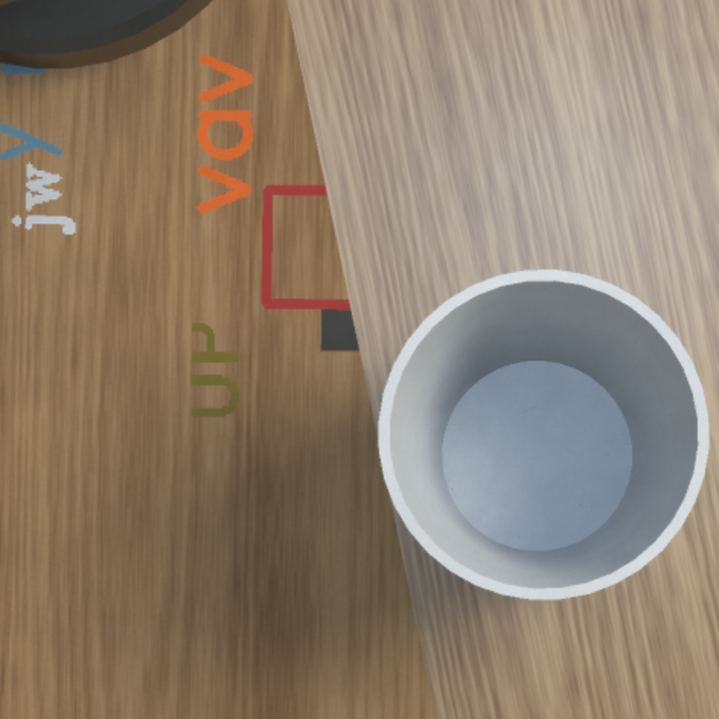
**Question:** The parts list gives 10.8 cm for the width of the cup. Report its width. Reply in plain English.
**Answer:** 10.8 cm

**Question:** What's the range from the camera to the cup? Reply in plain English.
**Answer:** It's 136.6 cm away.

